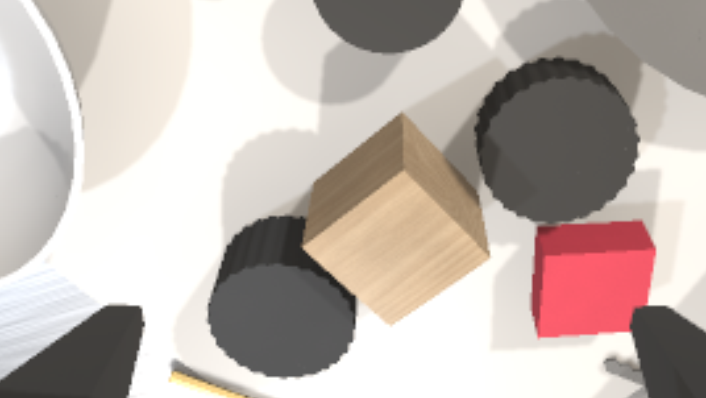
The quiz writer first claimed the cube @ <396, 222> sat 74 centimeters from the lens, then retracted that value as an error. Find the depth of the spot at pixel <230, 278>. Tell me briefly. 25.3 centimeters from the camera.
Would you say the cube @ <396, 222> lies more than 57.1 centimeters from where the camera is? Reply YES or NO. NO
